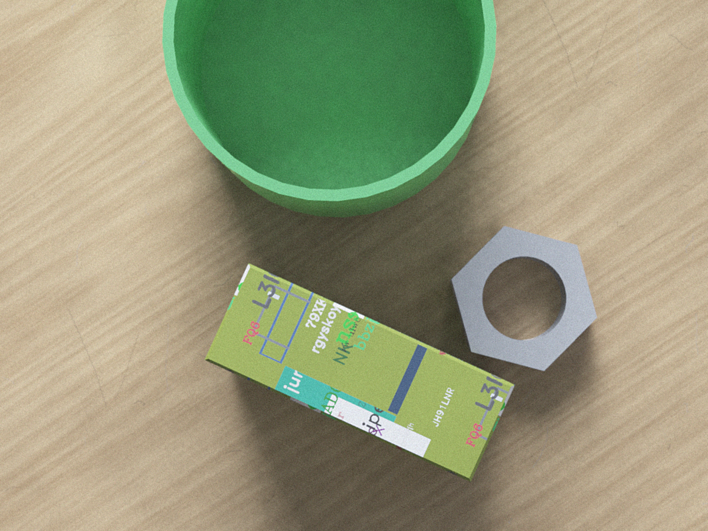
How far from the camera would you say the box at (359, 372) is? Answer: Maybe 61.3 cm.
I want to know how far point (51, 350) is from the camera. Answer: 70 cm from the camera.
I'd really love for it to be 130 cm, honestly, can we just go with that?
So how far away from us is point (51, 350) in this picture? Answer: Its depth is about 70 cm.
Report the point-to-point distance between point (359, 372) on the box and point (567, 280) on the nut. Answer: About 9.3 cm apart.
